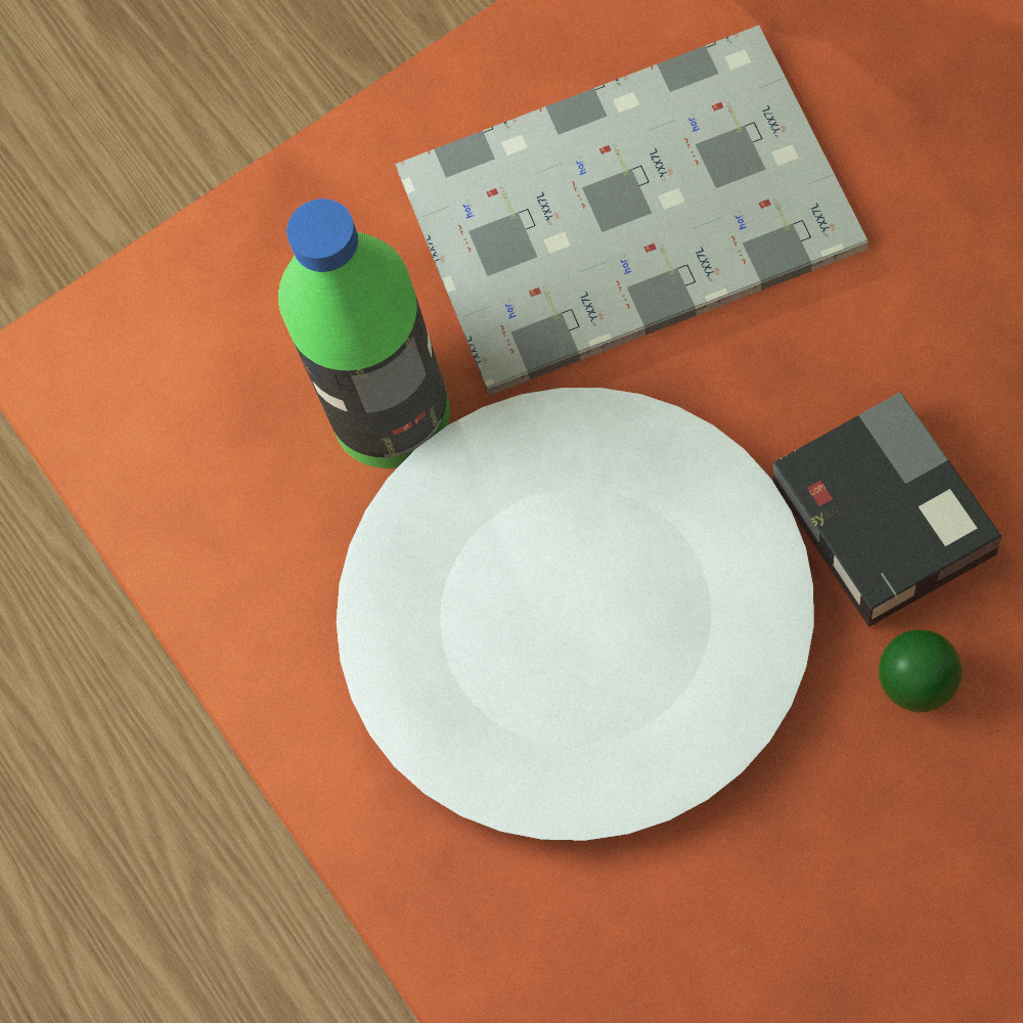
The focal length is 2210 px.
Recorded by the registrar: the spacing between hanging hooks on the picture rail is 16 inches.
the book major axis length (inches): 8
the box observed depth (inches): 43
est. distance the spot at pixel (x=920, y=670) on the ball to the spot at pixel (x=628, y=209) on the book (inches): 12
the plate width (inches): 9
